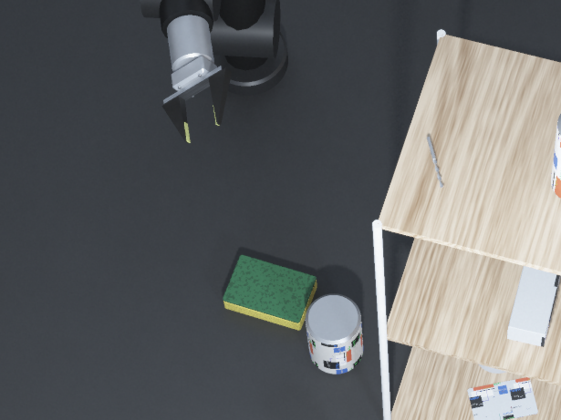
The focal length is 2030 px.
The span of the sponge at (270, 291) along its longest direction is 0.12 m.
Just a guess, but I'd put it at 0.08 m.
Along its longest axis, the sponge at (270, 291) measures 0.12 m.
